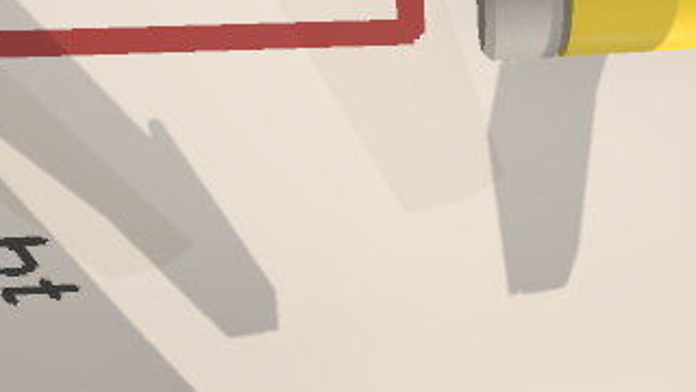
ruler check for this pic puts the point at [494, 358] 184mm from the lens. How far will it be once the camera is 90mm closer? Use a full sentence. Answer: That comes to 94mm.
